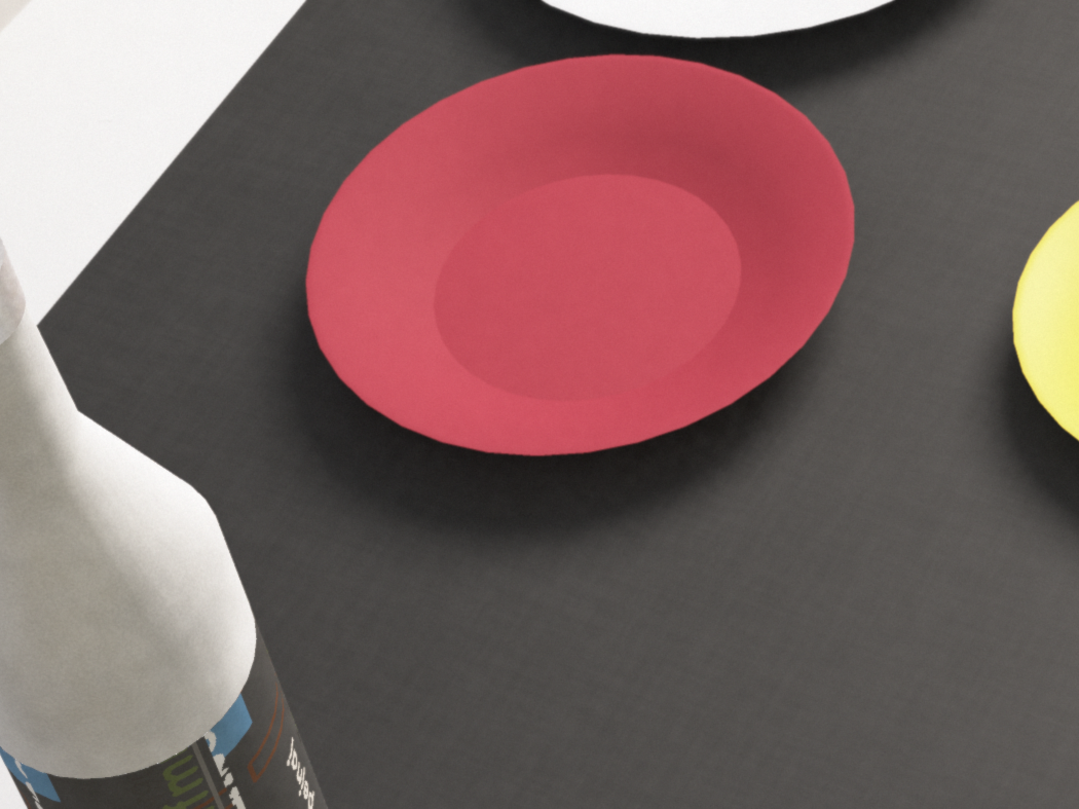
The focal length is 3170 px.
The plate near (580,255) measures 19 cm across.
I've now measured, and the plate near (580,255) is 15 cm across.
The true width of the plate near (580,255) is 15 cm.
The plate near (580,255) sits 88 cm from the camera.
